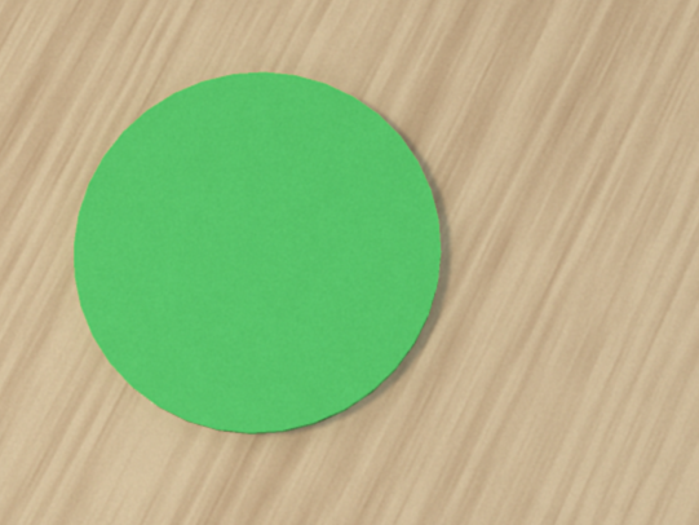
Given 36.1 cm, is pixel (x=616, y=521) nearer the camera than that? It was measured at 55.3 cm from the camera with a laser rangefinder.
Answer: Nope.
